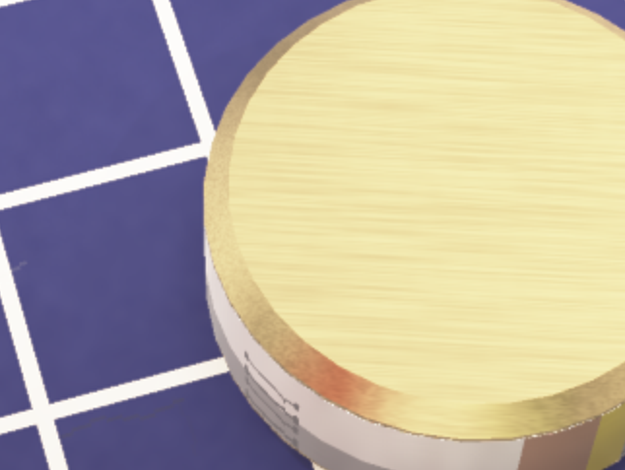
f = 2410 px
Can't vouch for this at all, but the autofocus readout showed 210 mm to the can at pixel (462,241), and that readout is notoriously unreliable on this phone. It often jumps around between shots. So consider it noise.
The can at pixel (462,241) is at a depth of 380 mm.
